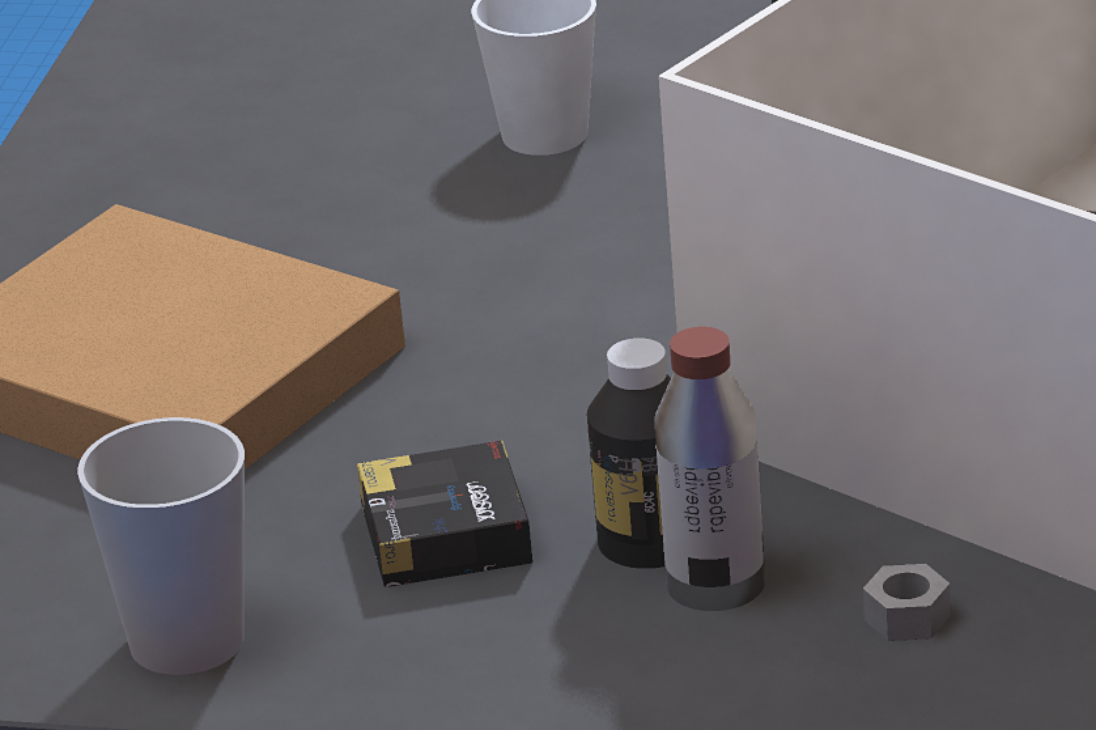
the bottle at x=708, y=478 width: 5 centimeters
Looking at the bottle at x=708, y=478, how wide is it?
5 centimeters
